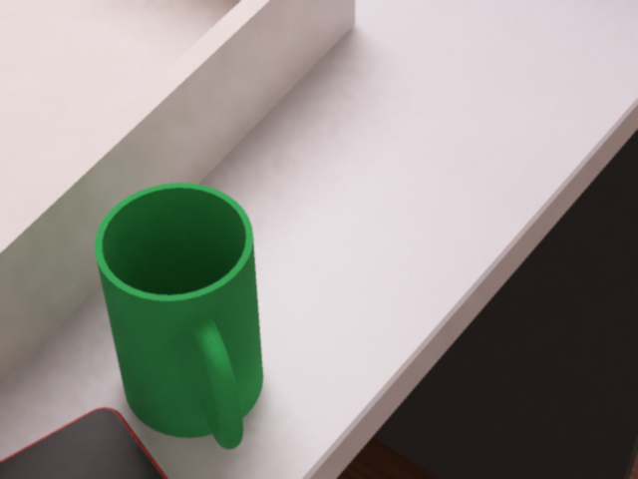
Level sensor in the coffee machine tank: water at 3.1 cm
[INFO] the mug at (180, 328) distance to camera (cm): 53.7
